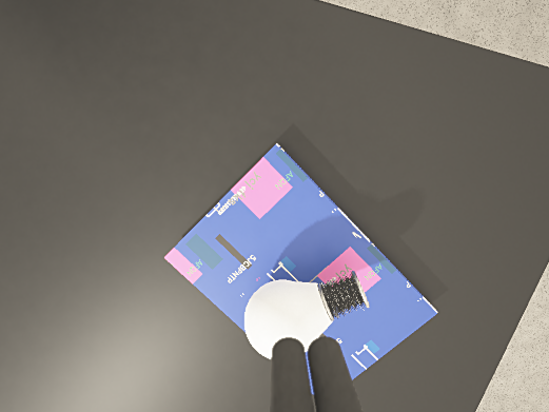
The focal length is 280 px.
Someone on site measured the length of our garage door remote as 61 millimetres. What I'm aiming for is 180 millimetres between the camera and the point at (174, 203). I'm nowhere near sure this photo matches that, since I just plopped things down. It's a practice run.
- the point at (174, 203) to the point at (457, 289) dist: 231 millimetres
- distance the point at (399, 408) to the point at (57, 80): 374 millimetres
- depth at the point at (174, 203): 218 millimetres
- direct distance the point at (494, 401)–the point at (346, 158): 1623 millimetres
